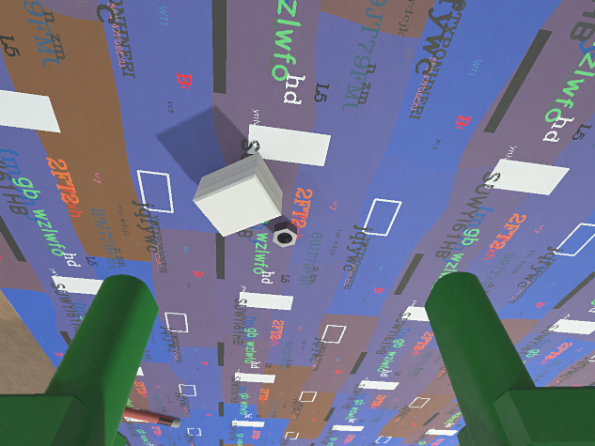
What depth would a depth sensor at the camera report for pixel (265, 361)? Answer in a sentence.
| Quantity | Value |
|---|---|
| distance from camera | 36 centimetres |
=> Seen from the camera, pixel (265, 361) lies at a depth of 36 centimetres.
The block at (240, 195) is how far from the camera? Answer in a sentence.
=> The camera is separated from the block at (240, 195) by 18.1 centimetres.
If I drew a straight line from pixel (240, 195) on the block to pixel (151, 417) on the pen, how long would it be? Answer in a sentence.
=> A straight line from pixel (240, 195) on the block to pixel (151, 417) on the pen would be 42.1 centimetres long.
